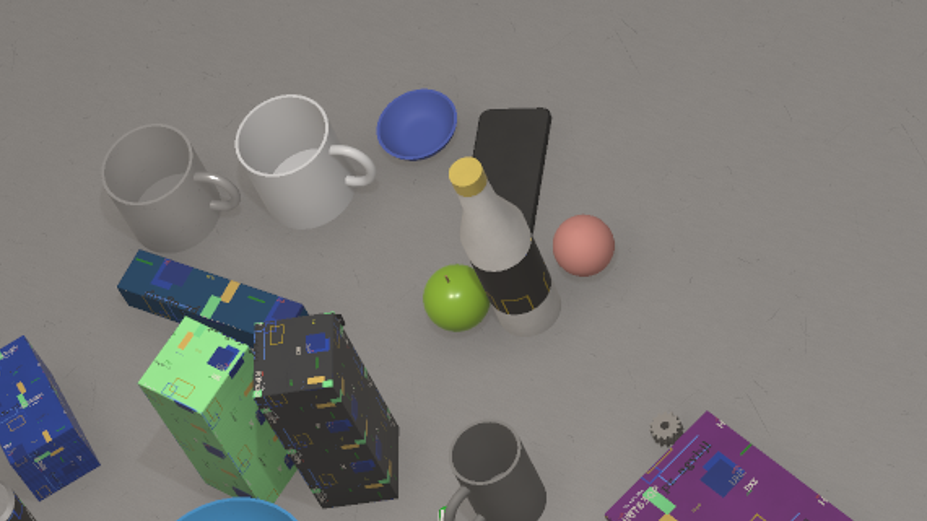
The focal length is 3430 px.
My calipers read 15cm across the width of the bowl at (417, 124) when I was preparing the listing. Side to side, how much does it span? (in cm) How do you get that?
Real size: about 15.0 cm (as stated)
No estimate is needed, so the answer is 15.0 cm.
